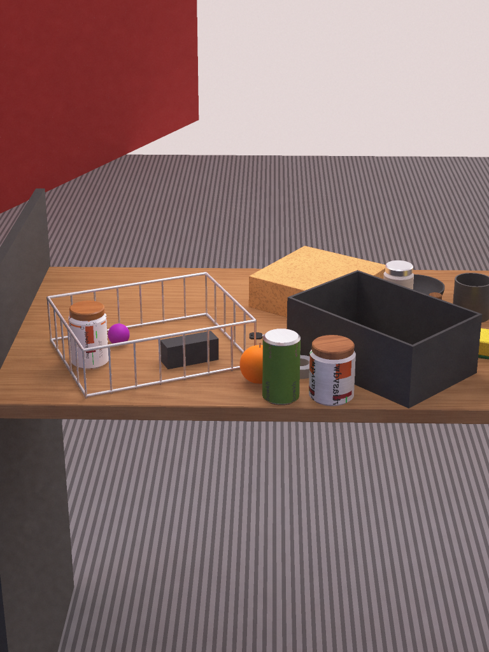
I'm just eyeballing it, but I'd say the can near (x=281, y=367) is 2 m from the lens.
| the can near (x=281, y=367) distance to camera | 2.02 m |
